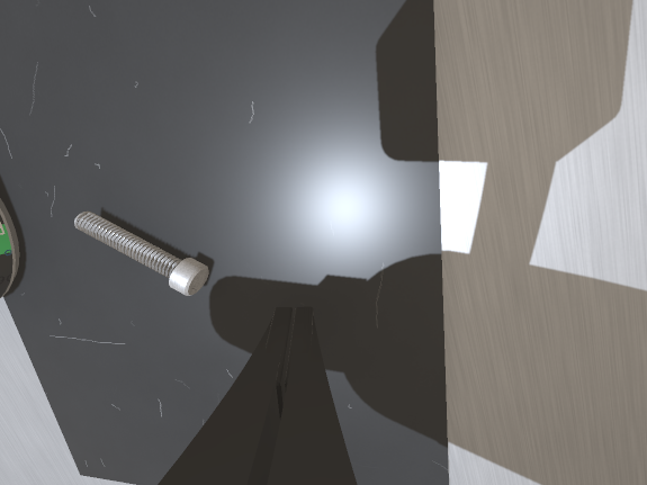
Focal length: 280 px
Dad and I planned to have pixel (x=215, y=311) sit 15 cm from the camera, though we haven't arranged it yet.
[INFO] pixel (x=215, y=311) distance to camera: 11 cm
